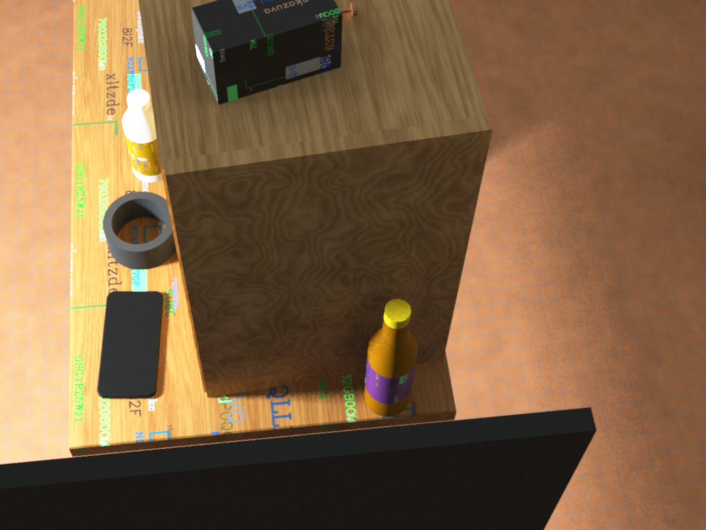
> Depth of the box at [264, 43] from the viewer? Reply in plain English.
About 1072 mm.
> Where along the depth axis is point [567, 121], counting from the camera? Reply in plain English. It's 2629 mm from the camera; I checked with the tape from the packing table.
The camera is 2629 mm from point [567, 121].
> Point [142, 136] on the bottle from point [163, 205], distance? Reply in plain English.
91 mm
